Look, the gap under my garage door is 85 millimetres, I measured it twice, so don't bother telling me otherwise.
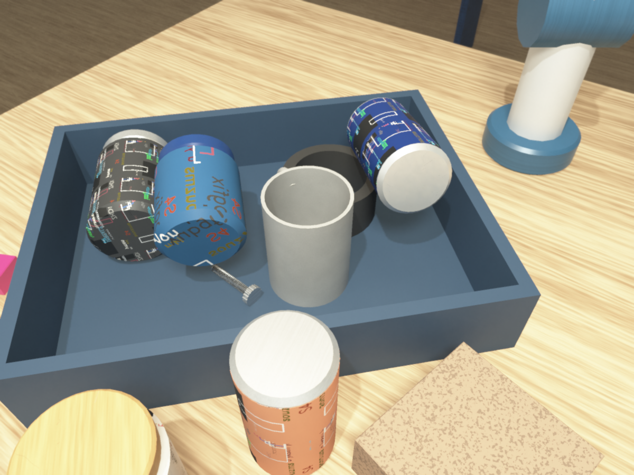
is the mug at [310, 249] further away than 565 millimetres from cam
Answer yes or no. No.
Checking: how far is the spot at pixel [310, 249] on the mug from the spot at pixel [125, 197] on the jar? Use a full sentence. The vector from the spot at pixel [310, 249] on the mug to the spot at pixel [125, 197] on the jar has a length of 176 millimetres.
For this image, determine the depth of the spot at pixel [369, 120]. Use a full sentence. The depth at the spot at pixel [369, 120] is 485 millimetres.
